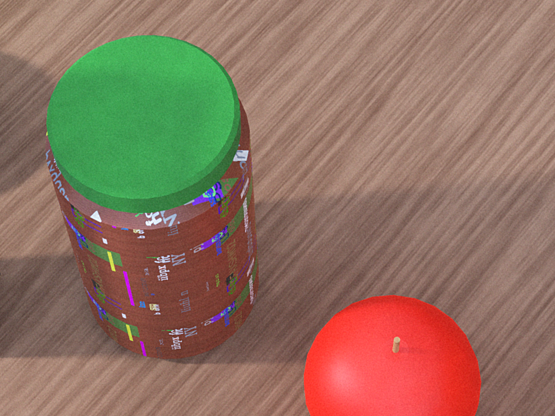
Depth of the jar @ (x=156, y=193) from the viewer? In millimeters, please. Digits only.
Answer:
547
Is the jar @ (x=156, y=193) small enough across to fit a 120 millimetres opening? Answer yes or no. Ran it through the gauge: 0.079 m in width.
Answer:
Yes
